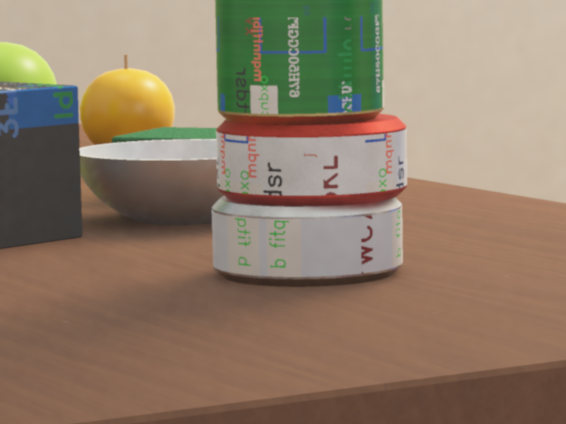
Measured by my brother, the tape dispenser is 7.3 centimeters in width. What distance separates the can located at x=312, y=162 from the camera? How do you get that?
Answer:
True size ~ 3.5 cm
Edge pixels: (310, 125), (313, 205)
Size in pixels = sqrt((313 - 310)**2 + (205 - 125)**2) = 80 px
Focal length ~ 2270 px
Distance = focal length * true size / size in pixels = 2270 * 3.5 / 80 = 99.3 cm
